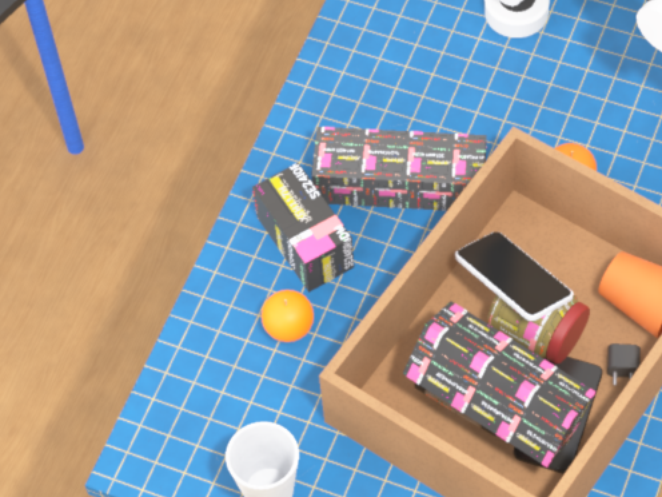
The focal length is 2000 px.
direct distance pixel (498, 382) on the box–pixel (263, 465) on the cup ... 0.3m
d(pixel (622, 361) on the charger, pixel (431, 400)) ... 0.2m
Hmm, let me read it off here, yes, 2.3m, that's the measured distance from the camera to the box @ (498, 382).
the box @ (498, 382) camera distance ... 2.3m
